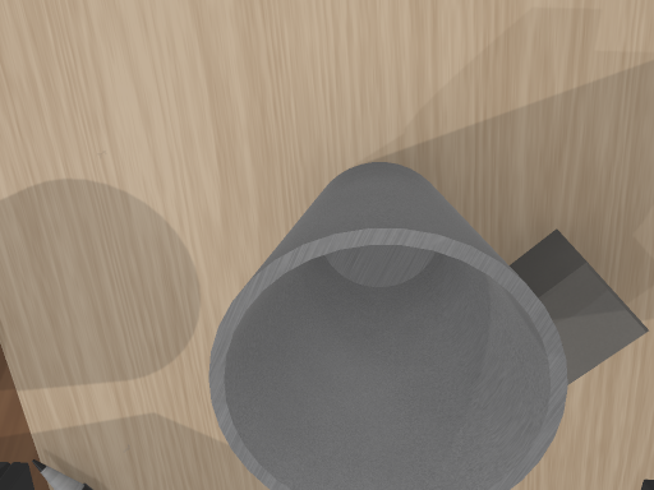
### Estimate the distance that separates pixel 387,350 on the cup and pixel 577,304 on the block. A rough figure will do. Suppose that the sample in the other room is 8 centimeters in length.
6 centimeters

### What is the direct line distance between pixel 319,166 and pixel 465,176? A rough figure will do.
5 centimeters

